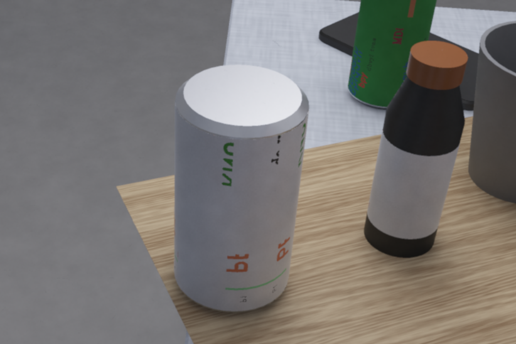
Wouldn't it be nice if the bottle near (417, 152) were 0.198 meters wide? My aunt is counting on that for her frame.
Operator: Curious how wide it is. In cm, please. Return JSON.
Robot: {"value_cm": 4.2}
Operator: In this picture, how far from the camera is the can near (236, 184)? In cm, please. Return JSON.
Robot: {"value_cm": 41.3}
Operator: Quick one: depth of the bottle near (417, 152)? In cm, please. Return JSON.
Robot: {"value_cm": 46.7}
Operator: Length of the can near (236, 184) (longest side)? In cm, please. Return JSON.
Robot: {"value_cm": 13.2}
